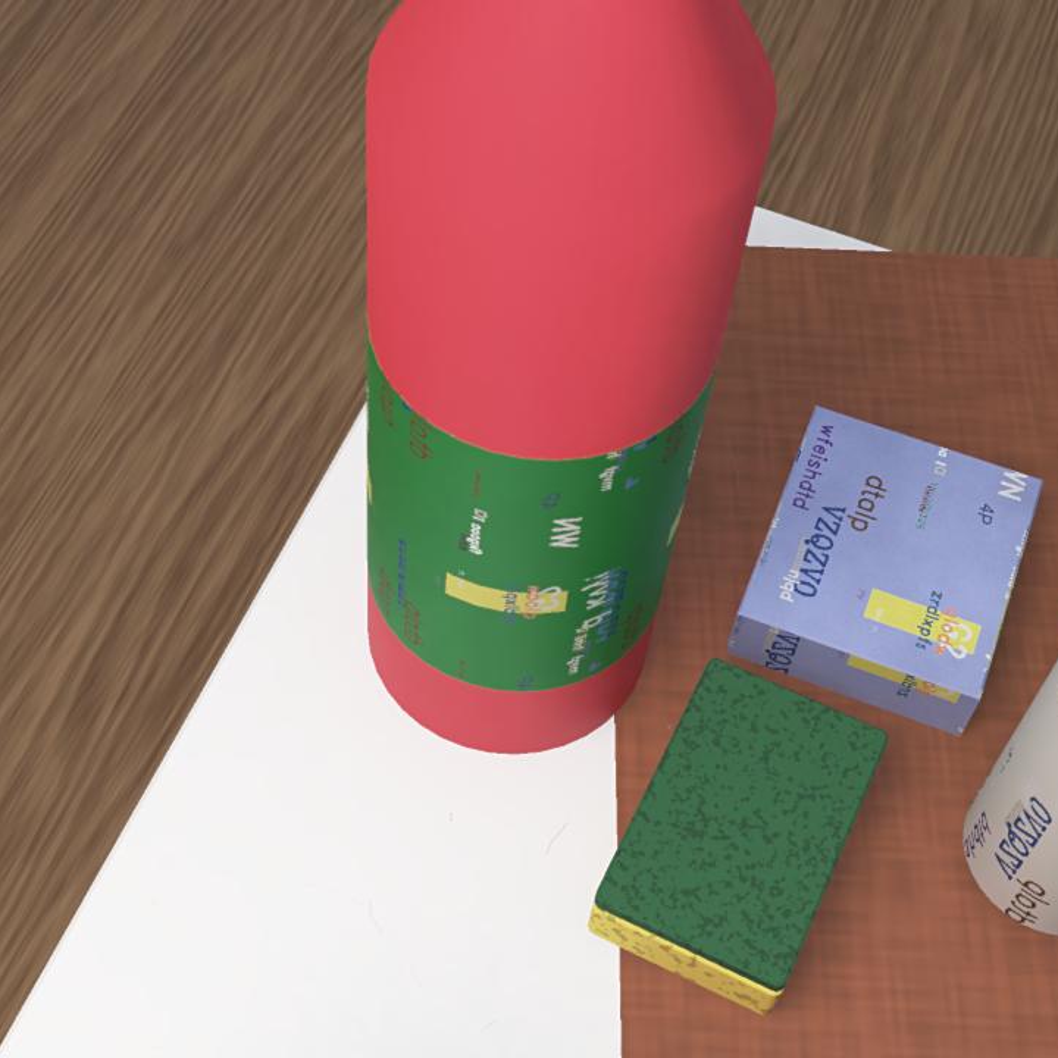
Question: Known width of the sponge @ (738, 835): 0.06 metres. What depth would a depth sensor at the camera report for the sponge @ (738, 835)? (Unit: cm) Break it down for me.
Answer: True size = 6.0 cm (as stated)
Opposite edges: (646, 789), (830, 876)
Apparent size = √((830 - 646)² + (876 - 789)²) = 204 px
Focal length ≈ 1970 px
Depth = focal length · true size / apparent size = 1970 · 6.0 / 204 = 57.9 cm
